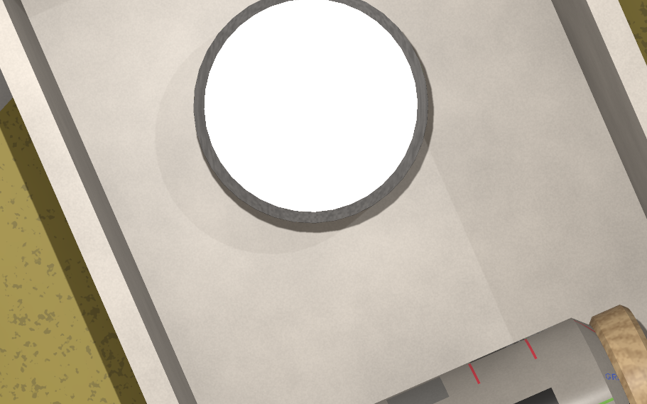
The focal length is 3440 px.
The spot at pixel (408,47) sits 1.2 metres from the camera.
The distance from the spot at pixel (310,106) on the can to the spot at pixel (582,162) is 0.1 metres.
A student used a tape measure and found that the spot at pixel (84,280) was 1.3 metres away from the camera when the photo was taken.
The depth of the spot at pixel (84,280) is 1.3 metres.
